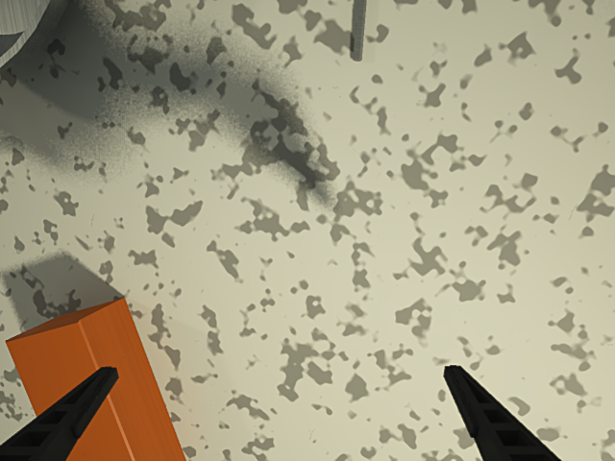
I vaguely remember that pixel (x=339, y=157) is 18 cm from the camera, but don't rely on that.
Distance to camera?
16.3 cm
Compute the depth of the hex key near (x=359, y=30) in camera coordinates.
15 cm
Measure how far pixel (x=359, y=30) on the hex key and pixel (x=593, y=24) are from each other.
8.6 cm
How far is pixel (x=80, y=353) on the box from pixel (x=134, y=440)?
4.9 cm
